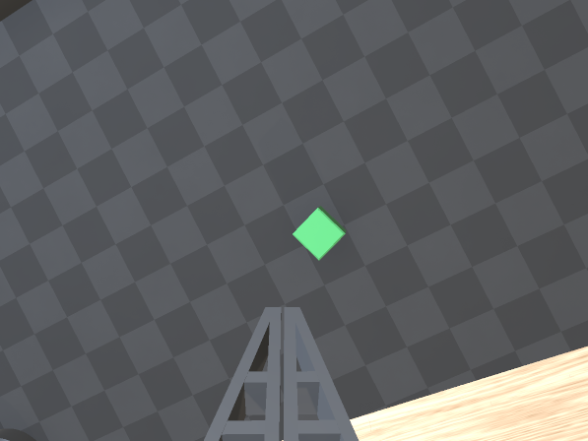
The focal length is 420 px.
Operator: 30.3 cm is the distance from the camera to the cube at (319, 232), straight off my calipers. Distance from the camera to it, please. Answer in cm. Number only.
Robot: 30.3
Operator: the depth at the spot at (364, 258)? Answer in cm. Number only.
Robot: 32.7
